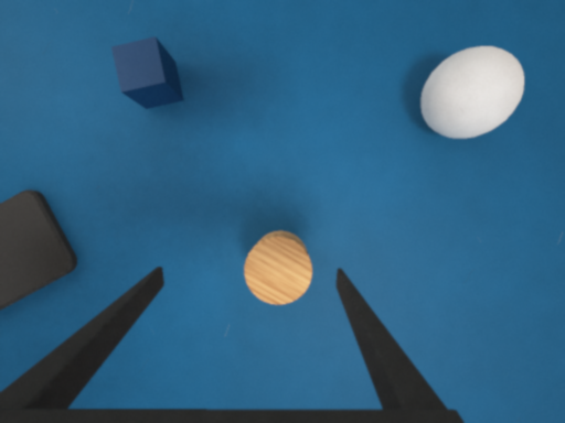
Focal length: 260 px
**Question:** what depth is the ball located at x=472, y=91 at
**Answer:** approximately 0.156 m

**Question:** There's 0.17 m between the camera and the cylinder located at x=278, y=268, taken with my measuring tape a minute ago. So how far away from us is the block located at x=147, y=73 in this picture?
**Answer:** approximately 0.181 m

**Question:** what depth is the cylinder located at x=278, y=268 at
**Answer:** 0.17 m

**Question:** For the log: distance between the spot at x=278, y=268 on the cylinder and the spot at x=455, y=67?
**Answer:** approximately 0.165 m

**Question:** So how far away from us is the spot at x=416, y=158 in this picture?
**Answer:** approximately 0.208 m

